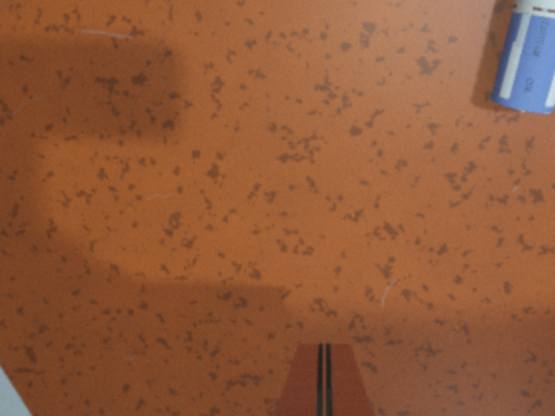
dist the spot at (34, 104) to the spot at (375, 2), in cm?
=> 14.2 centimetres.
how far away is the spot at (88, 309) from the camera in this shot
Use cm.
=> 25.4 centimetres.
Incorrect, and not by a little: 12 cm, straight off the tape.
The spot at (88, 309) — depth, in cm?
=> 12 centimetres.
